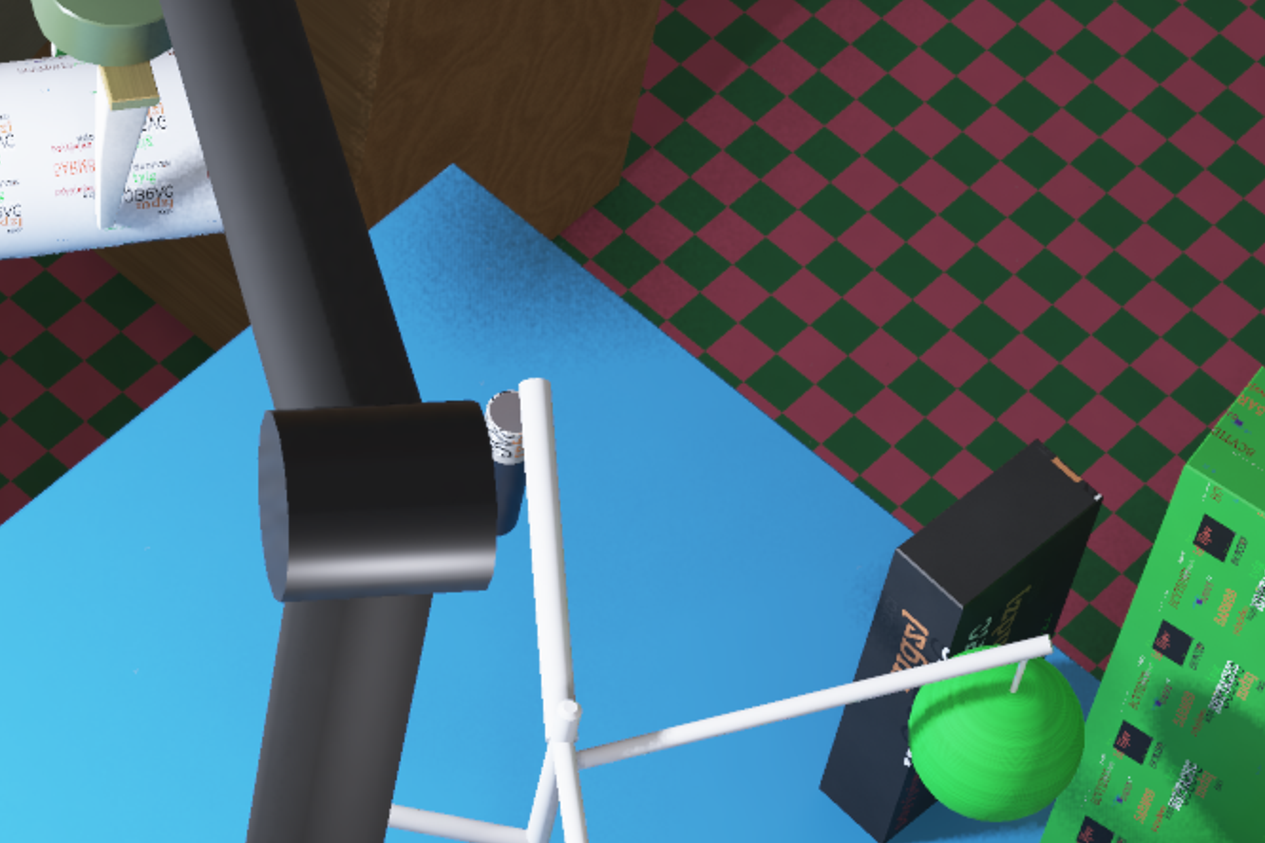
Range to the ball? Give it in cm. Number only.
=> 223
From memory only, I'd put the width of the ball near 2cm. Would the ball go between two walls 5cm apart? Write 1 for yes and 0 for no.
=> 0
